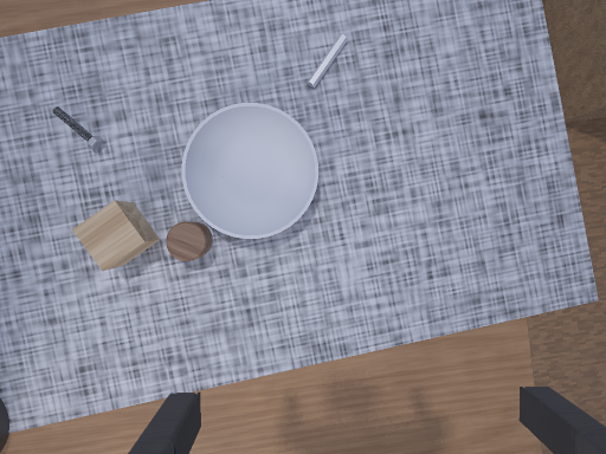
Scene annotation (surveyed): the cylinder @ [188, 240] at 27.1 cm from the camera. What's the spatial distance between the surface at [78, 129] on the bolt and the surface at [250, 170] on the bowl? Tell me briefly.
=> I get 12.7 cm.
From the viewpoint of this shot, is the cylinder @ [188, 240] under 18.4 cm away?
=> no
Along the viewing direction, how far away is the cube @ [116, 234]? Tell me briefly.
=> It's 26.1 cm away.
